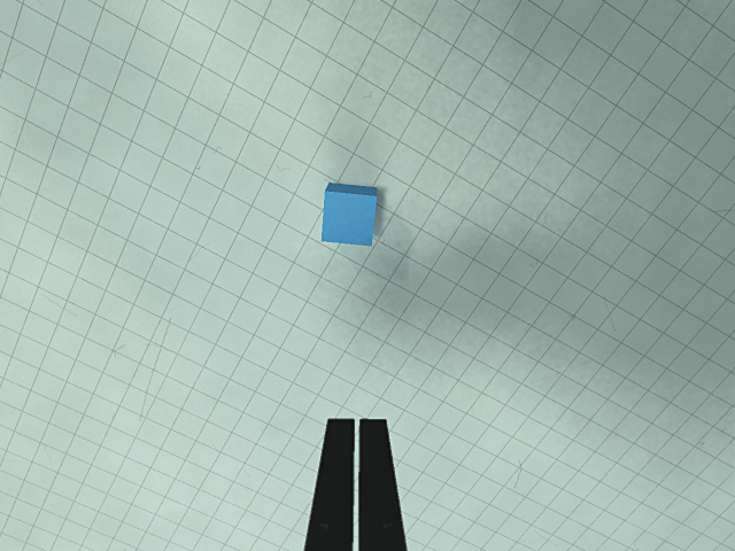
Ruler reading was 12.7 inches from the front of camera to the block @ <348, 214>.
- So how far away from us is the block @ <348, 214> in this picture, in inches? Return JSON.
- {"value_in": 12.7}
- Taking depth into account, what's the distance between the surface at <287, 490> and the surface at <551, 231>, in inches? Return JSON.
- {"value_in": 11.6}
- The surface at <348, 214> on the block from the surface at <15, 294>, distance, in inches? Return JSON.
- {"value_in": 10.1}
